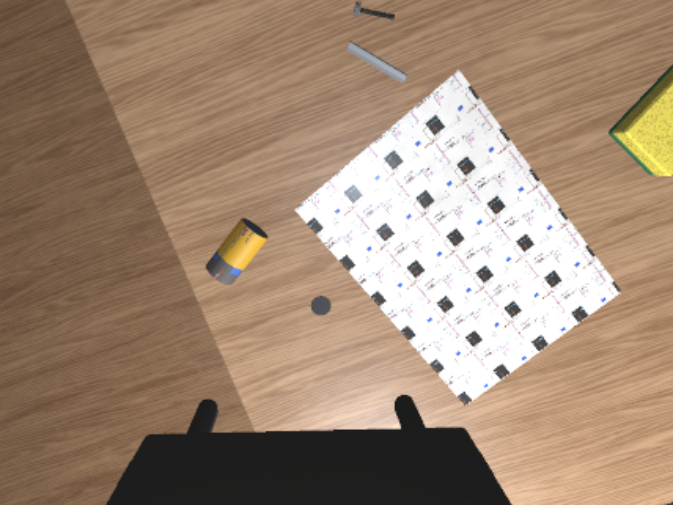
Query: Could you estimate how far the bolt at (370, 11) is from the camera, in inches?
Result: 14.9
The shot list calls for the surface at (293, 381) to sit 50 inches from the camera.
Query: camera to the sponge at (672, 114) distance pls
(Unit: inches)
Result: 15.8
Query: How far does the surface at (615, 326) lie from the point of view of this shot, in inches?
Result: 19
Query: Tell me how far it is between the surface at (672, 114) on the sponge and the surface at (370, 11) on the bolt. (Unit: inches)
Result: 11.7
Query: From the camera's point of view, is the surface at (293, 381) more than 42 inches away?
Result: no
